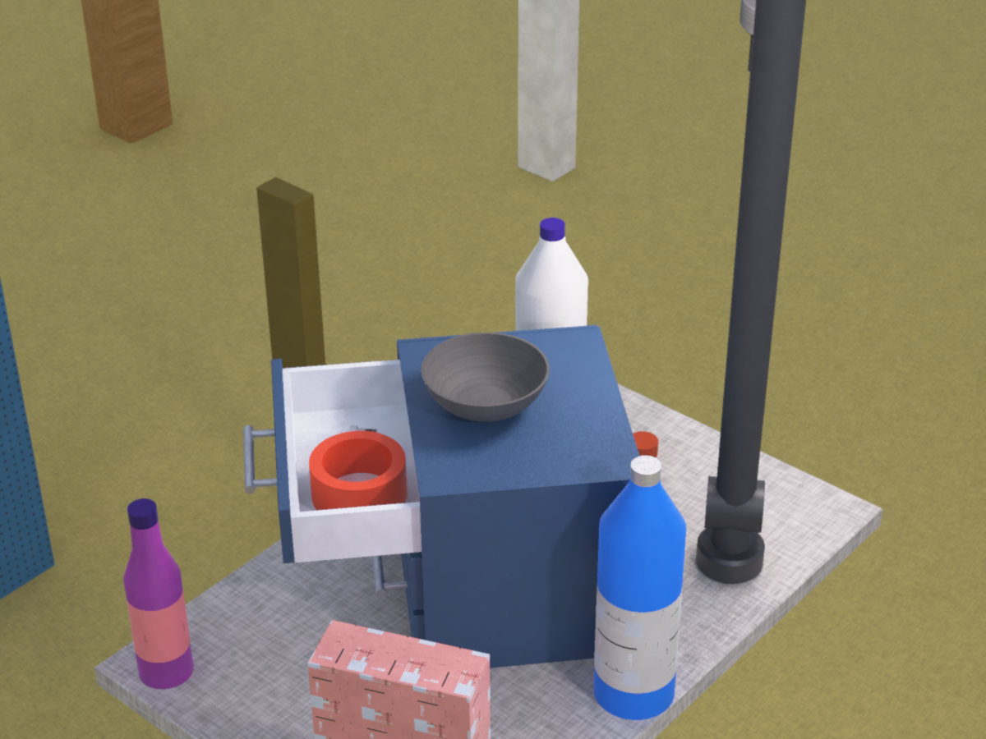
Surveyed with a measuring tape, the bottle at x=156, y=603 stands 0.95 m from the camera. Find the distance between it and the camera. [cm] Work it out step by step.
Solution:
Depth ≈ 95.0 cm (your figure)
There's nothing to calculate: the depth is 95.0 cm.
